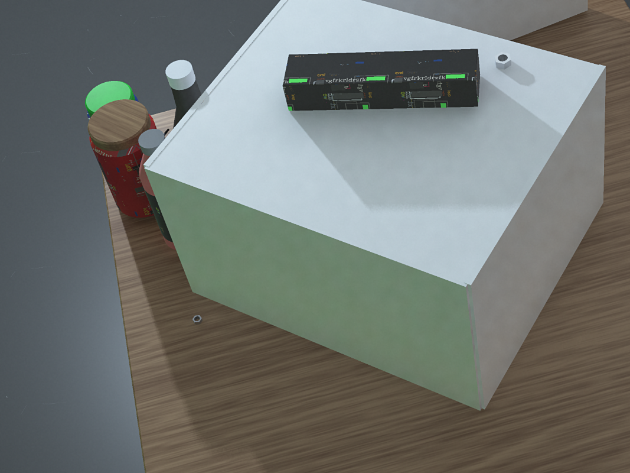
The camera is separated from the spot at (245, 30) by 2.83 m.
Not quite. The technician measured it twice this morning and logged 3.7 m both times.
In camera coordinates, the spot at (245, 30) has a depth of 3.7 m.
